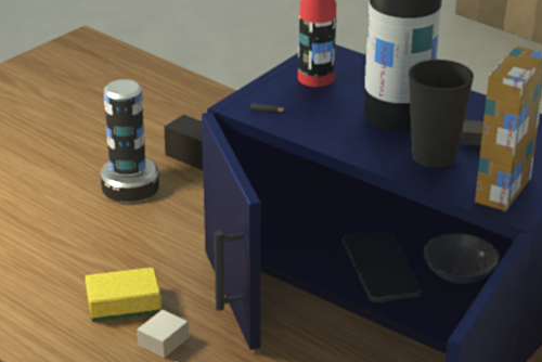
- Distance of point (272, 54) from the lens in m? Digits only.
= 4.1
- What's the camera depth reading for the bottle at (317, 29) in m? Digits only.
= 1.8
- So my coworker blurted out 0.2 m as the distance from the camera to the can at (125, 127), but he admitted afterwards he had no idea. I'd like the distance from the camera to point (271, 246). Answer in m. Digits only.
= 1.9
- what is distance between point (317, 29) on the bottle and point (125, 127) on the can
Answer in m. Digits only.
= 0.3
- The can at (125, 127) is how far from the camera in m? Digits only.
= 1.9
